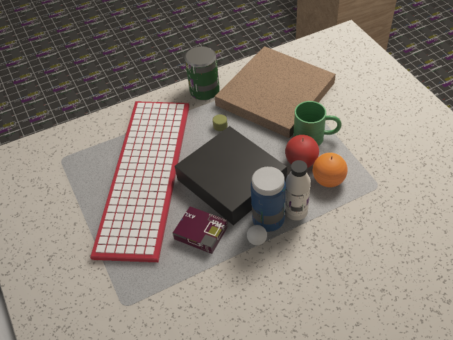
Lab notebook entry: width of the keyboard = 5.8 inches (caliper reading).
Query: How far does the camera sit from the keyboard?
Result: 50.6 inches.
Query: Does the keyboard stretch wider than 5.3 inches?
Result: Yes.
